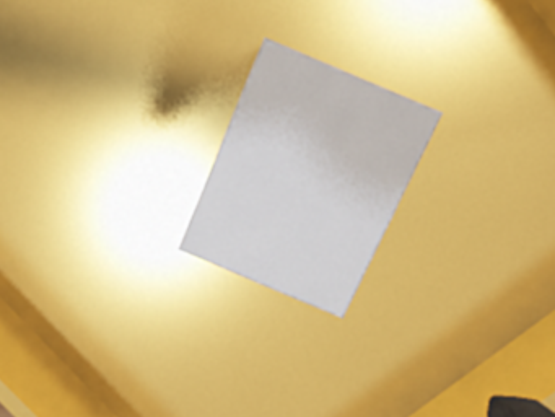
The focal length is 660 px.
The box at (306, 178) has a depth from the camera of 19.7 centimetres.
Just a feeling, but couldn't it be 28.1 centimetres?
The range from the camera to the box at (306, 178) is 19.7 centimetres.
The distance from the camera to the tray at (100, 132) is 24.2 centimetres.
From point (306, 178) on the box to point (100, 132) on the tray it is 8.9 centimetres.
